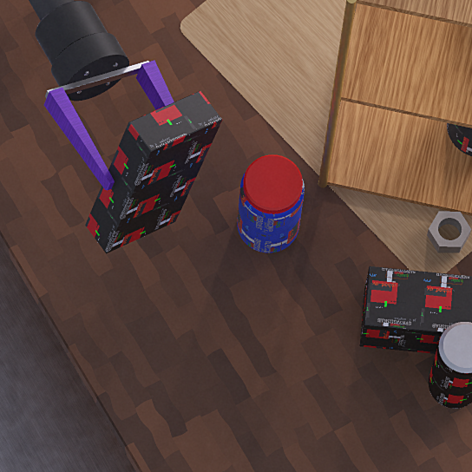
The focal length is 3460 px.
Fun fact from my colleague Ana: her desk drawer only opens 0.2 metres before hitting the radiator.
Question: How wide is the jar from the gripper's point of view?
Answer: Around 0.06 metres across.

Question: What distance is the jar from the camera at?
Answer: It's roughly 3.47 metres from the lens.

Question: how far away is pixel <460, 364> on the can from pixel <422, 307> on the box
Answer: Around 0.1 metres, point to point.

